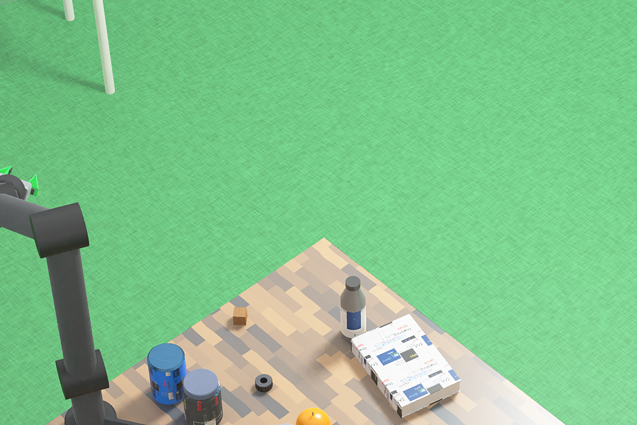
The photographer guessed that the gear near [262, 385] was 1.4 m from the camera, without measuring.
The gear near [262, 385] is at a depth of 3.5 m.
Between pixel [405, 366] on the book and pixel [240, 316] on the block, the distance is 0.4 m.
